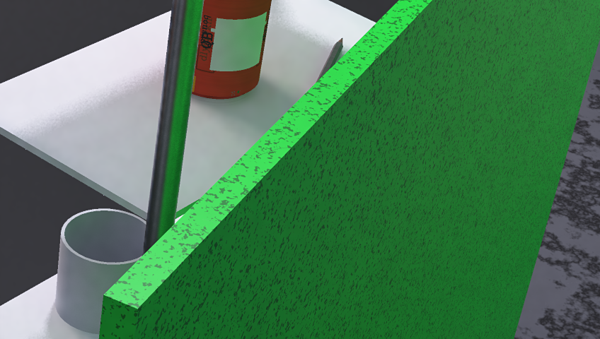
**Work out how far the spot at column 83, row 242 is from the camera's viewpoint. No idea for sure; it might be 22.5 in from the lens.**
Roughly 57 in

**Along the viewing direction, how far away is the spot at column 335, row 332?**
Roughly 48.7 in

